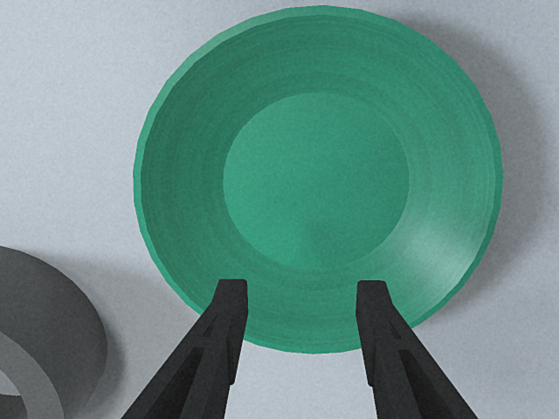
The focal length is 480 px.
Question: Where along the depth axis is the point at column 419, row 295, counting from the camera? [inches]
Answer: ~8.2 inches.

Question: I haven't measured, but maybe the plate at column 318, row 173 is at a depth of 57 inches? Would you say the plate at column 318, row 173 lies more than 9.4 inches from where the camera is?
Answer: No.

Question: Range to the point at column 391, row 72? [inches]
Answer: ~7 inches.

